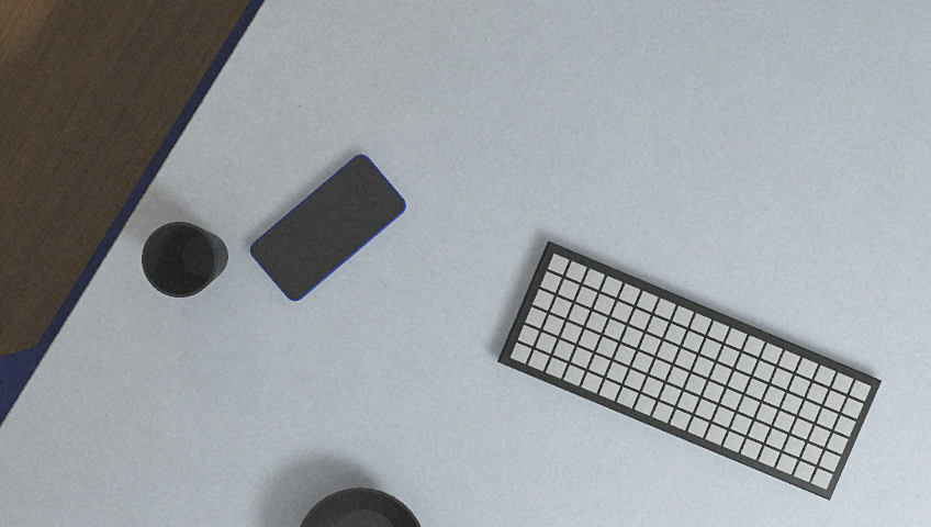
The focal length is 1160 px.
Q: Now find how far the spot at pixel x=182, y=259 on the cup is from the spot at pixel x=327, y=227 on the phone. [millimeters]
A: 148
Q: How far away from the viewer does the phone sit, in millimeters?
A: 1150
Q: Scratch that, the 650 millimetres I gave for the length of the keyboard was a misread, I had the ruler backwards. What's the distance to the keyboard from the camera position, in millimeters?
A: 1149
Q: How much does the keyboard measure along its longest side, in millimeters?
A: 357
